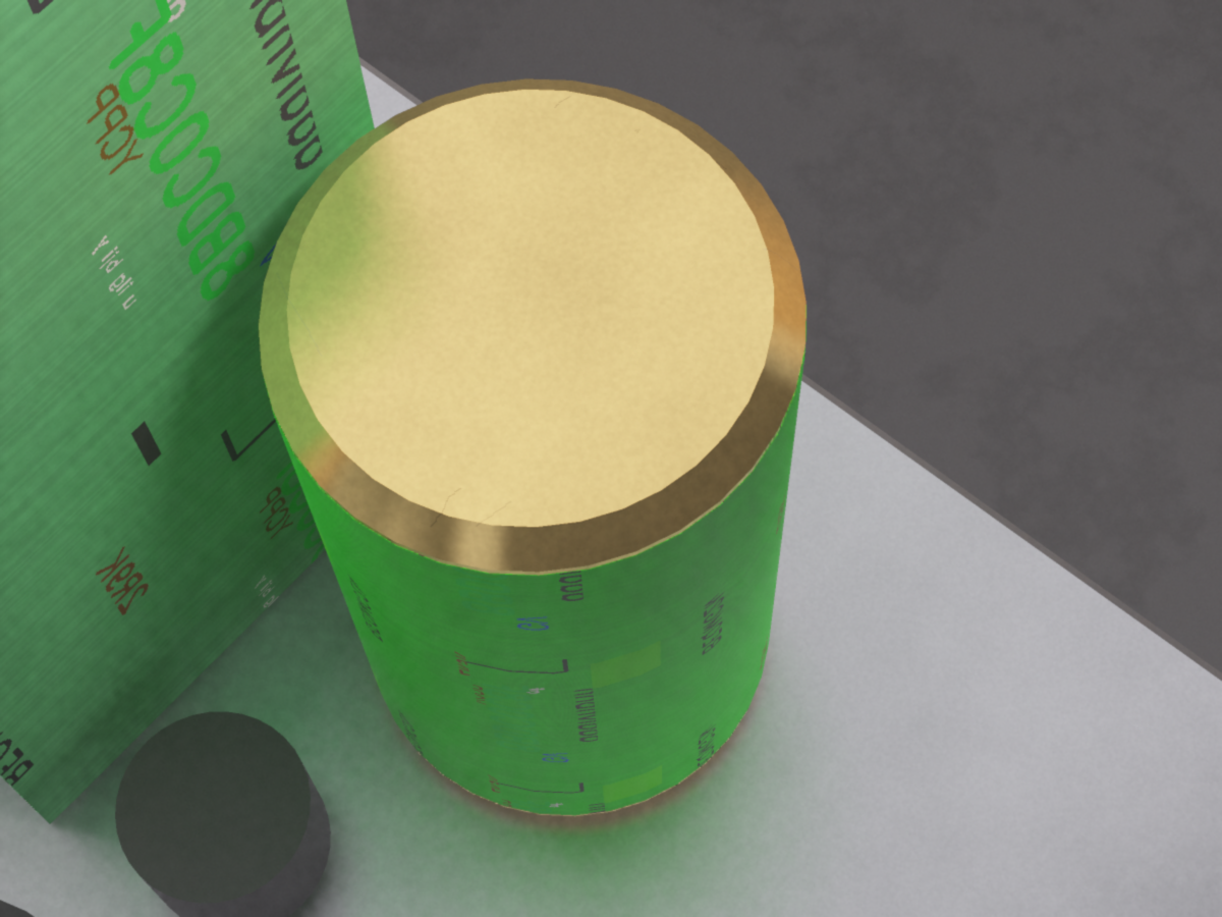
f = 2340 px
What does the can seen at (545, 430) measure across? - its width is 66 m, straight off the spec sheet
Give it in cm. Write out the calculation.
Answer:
66 m can't be right, so I'll go by the picture.
Depth: about 28.6 cm
Endpoints: (320, 533), (805, 347)
Apparent size = sqrt((805 - 320)^2 + (533 - 347)^2) = 519 px
Real size = depth * apparent size / focal length = 28.6 * 519 / 2340 = 6.3 cm
